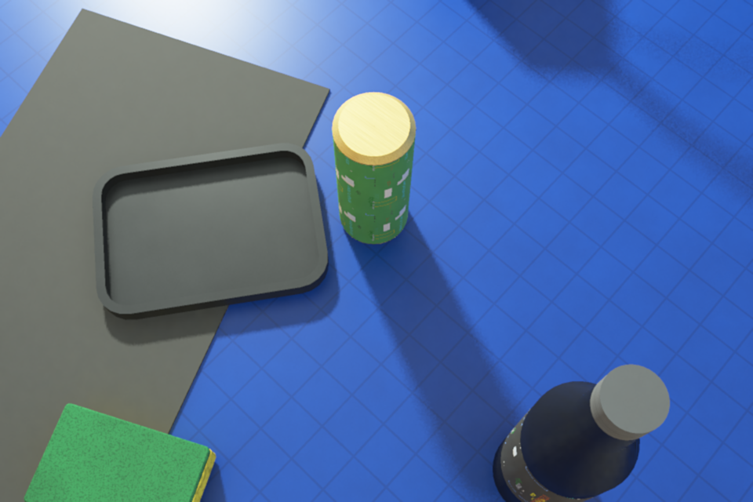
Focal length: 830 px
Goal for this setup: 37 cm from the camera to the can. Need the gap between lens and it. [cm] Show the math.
True size ~ 5.0 cm
Edge pixels: (336, 168), (412, 168)
Size in pixels = 412 - 336 = 76 px
Depth = focal length * true size / size in pixels = 830 * 5.0 / 76 = 54.6 cm
